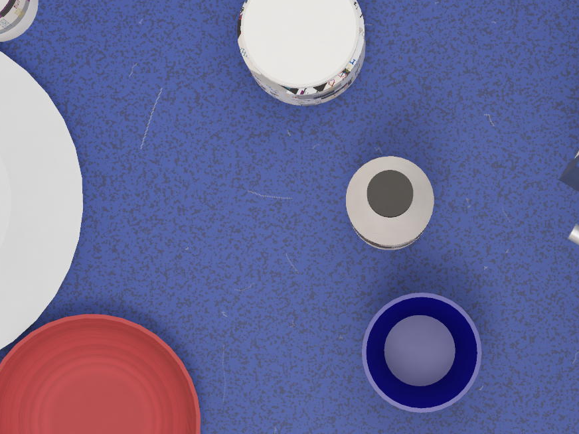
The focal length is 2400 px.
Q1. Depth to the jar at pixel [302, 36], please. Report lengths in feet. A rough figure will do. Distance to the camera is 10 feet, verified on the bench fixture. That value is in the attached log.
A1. 10

